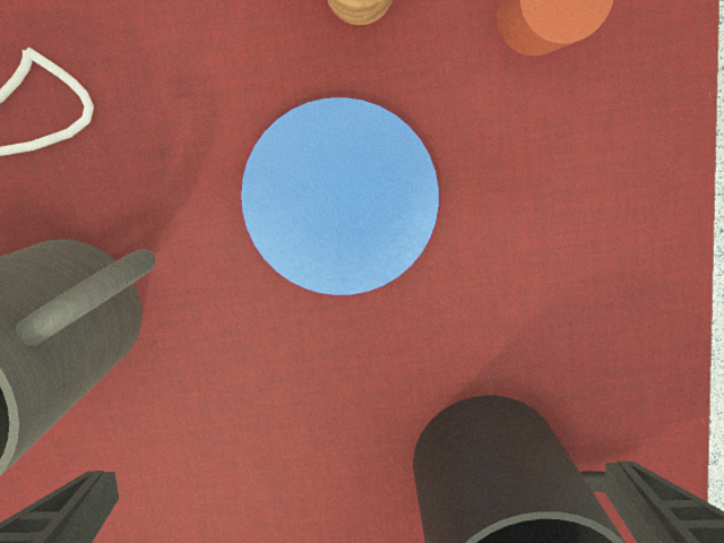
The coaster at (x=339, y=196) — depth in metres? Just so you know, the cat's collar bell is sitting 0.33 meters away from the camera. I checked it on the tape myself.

0.258

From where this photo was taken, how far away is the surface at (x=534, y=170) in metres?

0.26

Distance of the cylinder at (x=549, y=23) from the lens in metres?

0.21

